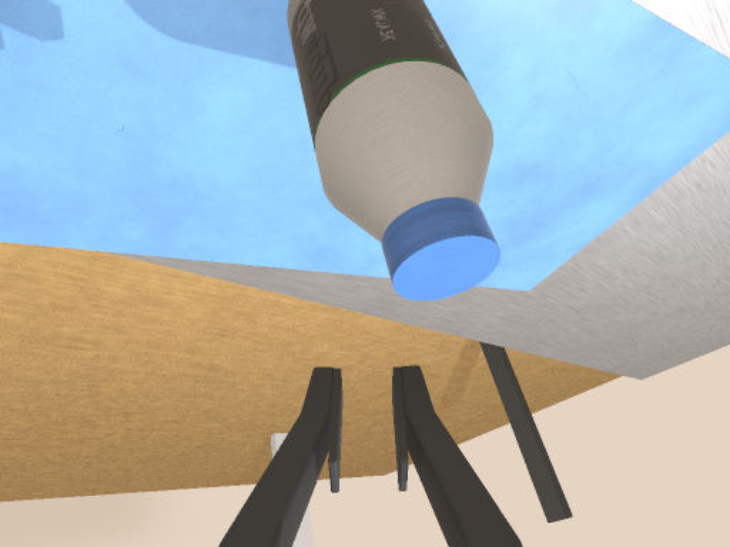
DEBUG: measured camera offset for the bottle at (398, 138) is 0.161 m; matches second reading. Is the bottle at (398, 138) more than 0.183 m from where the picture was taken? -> no
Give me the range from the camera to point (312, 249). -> approx. 0.432 m
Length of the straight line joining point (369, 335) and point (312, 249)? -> approx. 2.72 m
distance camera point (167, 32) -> approx. 0.245 m
